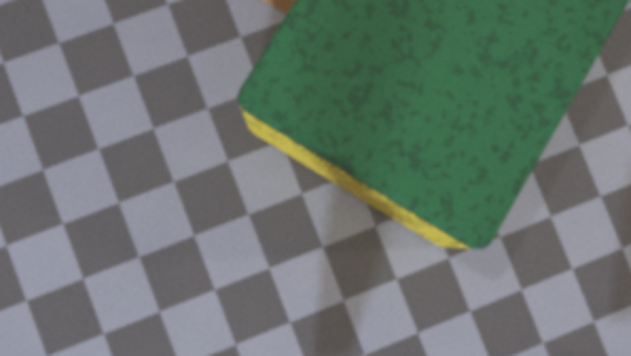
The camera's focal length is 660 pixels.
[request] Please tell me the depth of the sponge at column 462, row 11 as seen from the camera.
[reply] 14.7 cm
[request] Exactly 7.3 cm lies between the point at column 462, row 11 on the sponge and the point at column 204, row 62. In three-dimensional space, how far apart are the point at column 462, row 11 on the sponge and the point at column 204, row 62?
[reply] 7.3 cm
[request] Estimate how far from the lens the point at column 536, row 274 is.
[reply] 18.1 cm
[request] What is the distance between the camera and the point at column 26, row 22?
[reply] 18.2 cm
